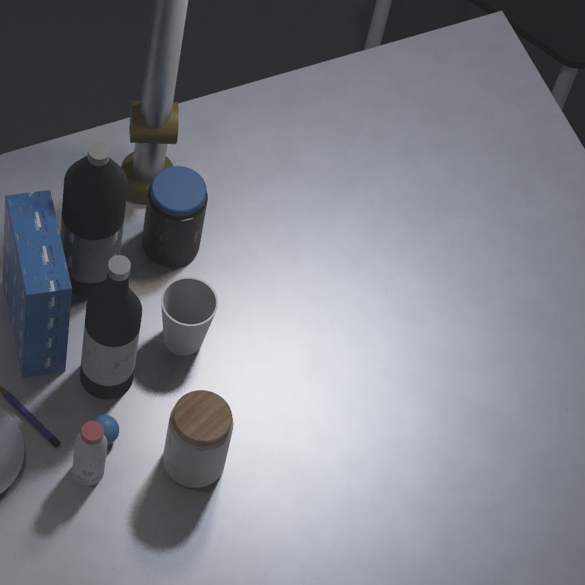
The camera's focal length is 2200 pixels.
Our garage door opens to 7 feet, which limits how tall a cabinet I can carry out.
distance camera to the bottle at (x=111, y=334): 10 feet
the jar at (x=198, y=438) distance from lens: 10 feet
